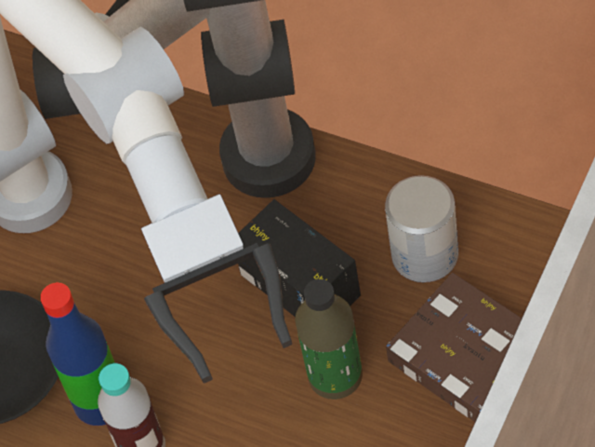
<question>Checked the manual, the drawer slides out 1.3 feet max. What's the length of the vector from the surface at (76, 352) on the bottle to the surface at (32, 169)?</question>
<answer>approx 1 foot</answer>
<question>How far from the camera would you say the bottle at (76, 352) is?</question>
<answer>Estimated at 6.6 feet.</answer>
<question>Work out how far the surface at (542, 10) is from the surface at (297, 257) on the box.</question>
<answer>About 4.6 feet apart.</answer>
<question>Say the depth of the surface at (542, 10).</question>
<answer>About 11.1 feet.</answer>
